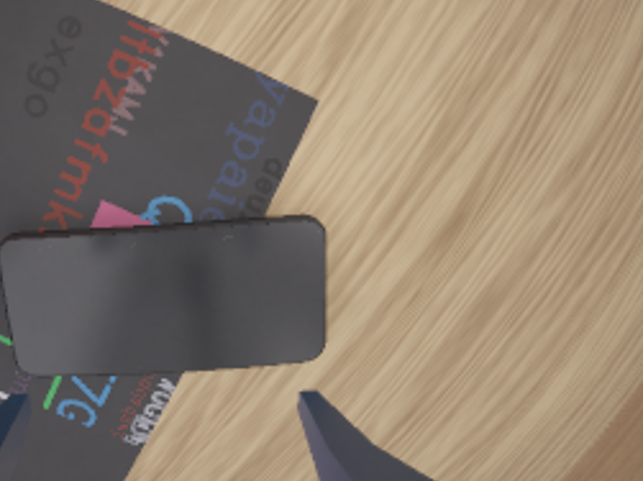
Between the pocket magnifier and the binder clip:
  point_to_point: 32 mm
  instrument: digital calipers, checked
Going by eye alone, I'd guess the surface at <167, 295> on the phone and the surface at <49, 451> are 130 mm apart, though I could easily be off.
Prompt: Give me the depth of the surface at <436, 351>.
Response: 311 mm

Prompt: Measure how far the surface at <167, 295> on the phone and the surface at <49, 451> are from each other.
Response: 120 mm

